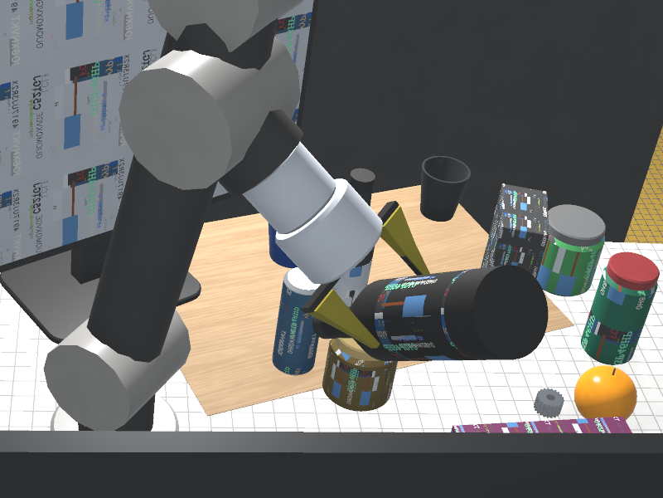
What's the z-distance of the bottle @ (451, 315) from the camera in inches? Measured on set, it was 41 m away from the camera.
About 41 inches, going by the photo. Is 41 m a typo?

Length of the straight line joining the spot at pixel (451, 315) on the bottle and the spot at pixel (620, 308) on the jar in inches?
About 25.3 inches.

